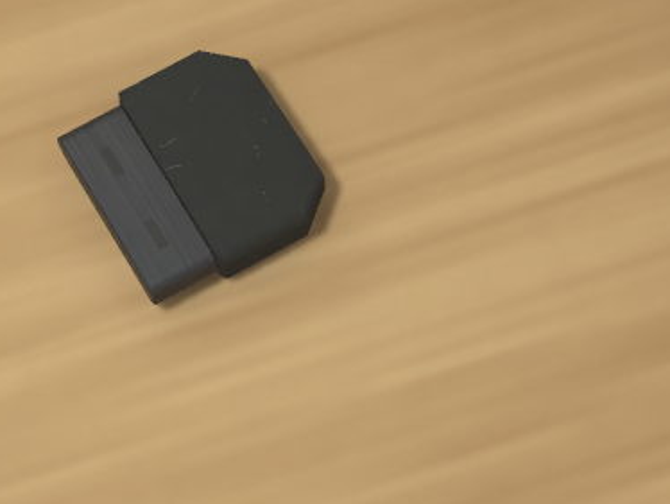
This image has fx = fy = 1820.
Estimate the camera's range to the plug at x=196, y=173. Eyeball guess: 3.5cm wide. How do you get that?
True size ≈ 3.3 cm
Endpoints: (106, 227), (285, 120)
Size in pixels = √((285 − 106)² + (227 − 120)²) = 209 px
Distance from the camera = focal length × true size / size in pixels = 1820 × 3.3 / 209 = 28.7 cm
